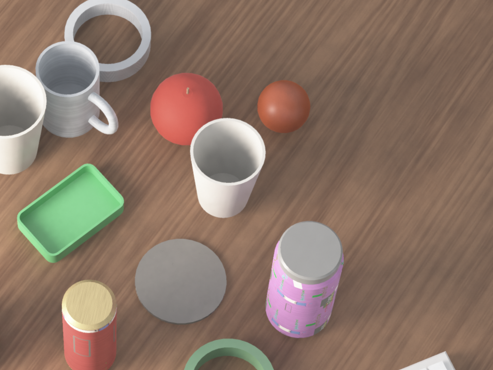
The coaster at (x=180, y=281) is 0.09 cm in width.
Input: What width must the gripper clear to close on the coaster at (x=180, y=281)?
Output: That 0.09 cm doesn't fit this picture. I'd estimate 0.09 metres.
